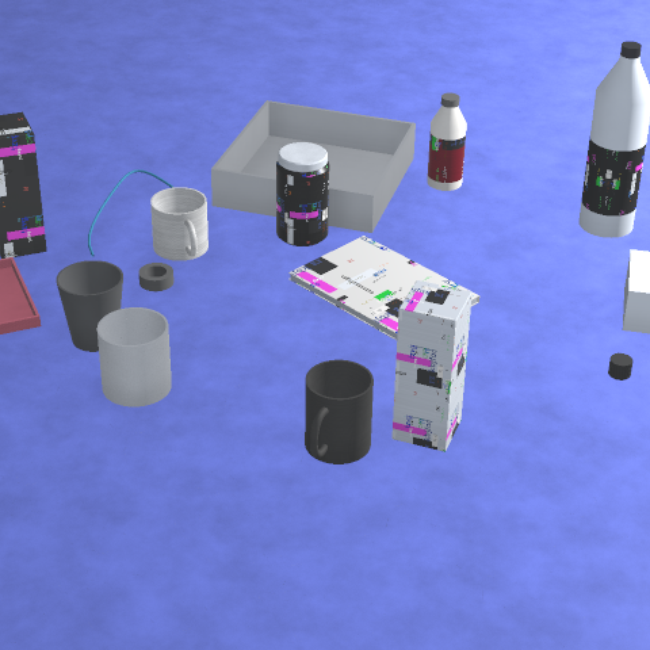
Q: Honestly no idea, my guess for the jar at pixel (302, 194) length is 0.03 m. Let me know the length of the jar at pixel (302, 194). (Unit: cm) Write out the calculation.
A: Depth ≈ 219.9 cm
Opposite edges: (302, 142), (302, 245)
Size in the image = 245 - 142 = 103 px
Focal length ≈ 1420 px
Physical size = depth · size in the image / focal length = 219.9 · 103 / 1420 = 16.0 cm
